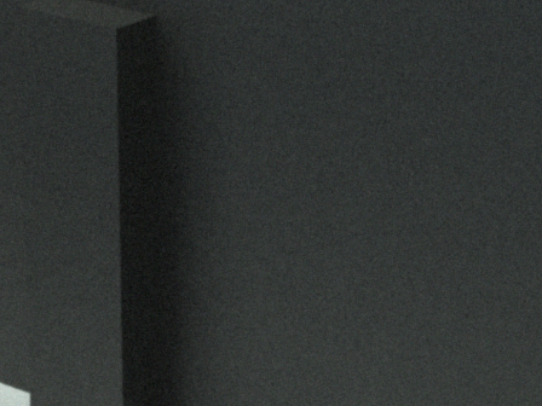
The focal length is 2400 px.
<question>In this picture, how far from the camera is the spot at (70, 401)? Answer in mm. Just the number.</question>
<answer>1050</answer>
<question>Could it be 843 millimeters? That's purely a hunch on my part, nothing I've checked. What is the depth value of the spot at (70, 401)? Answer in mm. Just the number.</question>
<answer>1050</answer>
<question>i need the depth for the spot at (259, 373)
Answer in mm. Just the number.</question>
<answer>1013</answer>
